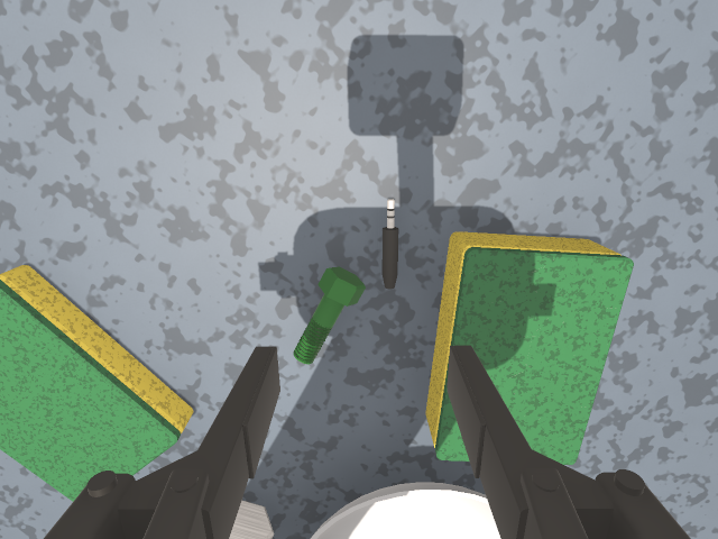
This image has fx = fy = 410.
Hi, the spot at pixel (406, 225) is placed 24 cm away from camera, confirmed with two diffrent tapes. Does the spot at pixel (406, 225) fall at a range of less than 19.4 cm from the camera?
no
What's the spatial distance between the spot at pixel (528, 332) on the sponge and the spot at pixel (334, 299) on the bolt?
approx. 10.6 cm
